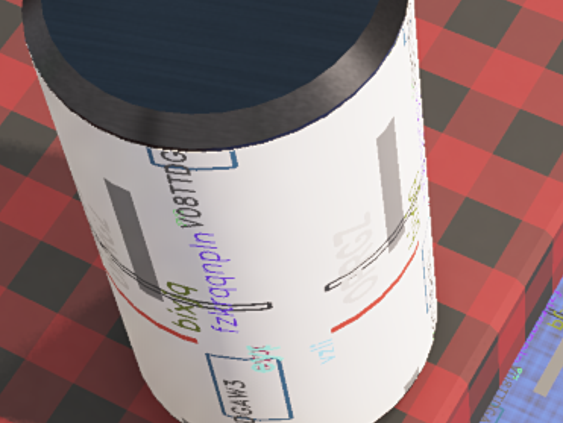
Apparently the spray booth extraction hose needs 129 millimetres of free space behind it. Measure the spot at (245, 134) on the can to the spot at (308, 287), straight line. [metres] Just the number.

0.05

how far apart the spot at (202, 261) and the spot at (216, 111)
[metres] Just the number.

0.041

